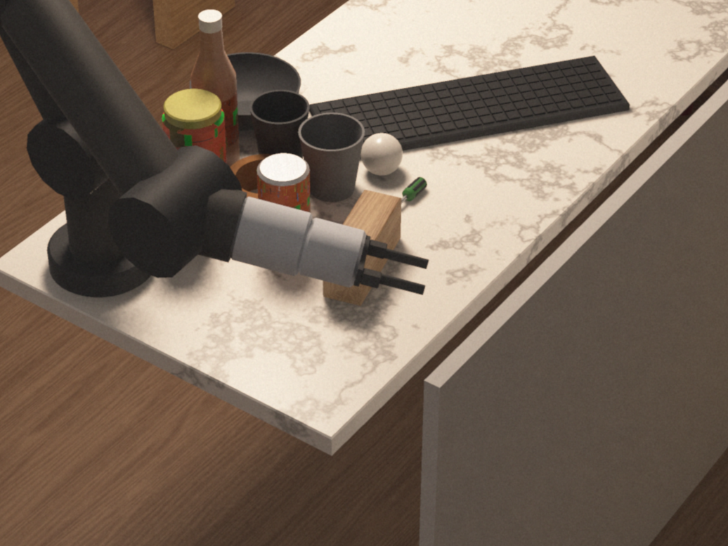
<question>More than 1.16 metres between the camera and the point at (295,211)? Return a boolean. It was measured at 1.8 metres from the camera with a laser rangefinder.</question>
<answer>True</answer>
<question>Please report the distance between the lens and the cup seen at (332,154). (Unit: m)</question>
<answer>2.11 metres</answer>
